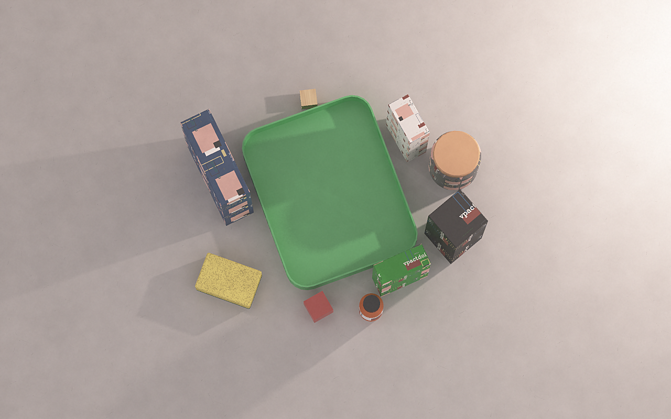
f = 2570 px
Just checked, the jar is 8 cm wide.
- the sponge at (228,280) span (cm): 10
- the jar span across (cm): 8
